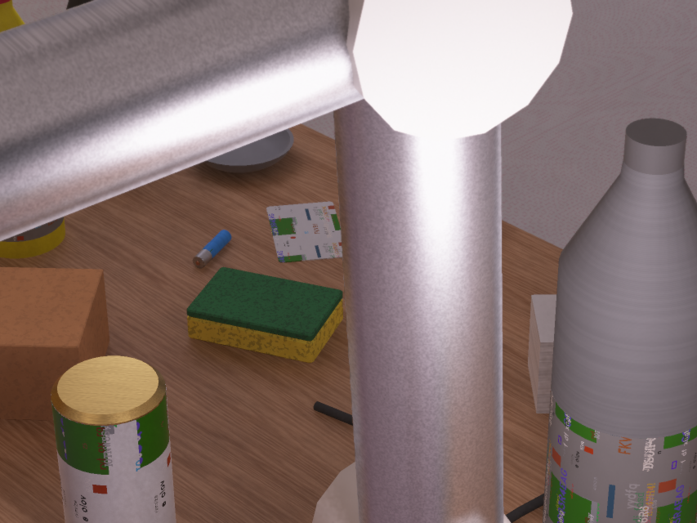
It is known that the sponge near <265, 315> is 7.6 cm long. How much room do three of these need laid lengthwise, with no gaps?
22.8 cm

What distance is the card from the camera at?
106.1 cm

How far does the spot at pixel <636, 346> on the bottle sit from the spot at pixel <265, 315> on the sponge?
31.1 cm

